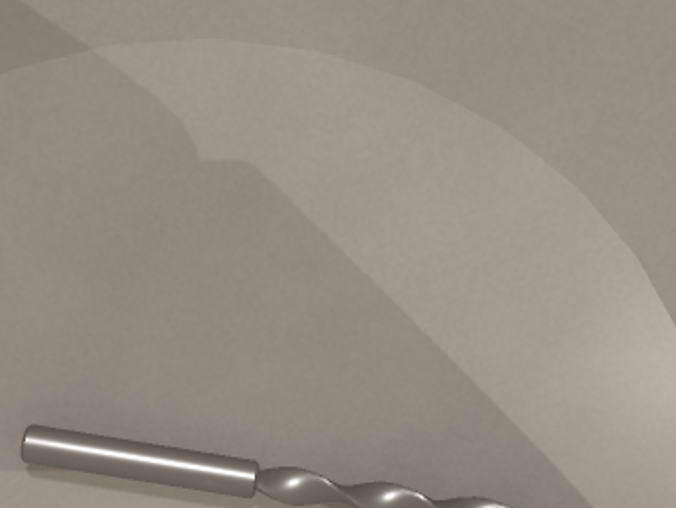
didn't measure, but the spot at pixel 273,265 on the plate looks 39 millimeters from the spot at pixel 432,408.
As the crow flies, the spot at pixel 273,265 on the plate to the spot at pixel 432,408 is 29 millimeters.
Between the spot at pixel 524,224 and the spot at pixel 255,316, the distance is 35 millimeters.
